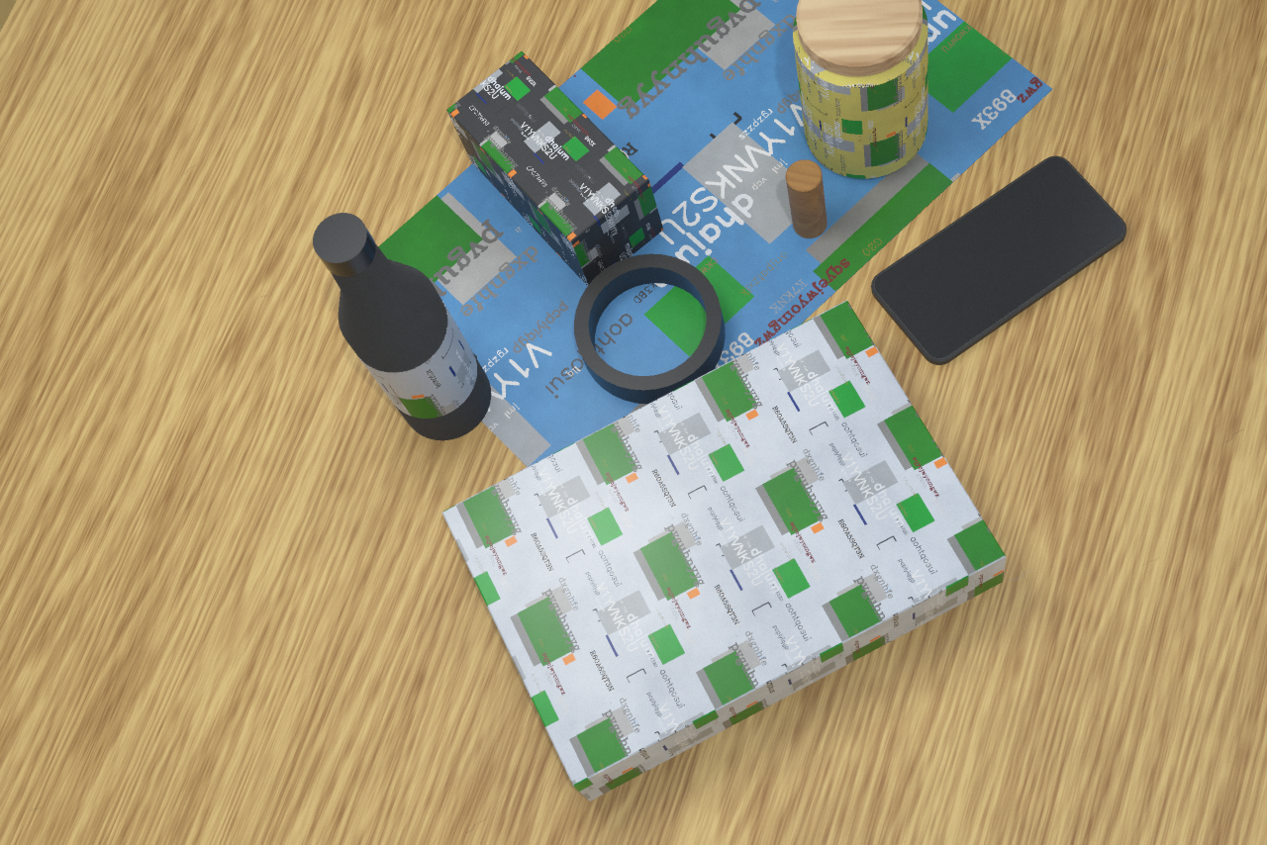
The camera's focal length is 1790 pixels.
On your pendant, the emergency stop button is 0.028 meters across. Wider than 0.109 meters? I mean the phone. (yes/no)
No.

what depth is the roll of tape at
1.163 meters.

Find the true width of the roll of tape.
0.095 meters.

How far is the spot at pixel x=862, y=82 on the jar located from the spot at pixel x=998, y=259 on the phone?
0.154 meters.

